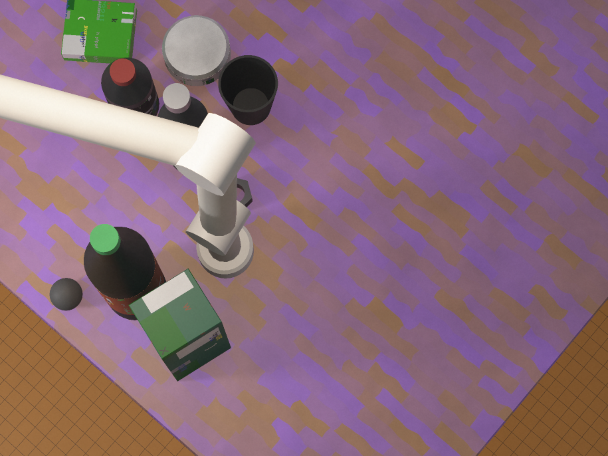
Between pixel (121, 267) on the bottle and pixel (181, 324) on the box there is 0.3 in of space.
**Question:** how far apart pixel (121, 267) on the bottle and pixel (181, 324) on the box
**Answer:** Roughly 0.3 feet. The 0.3 in figure must have the wrong number or unit.

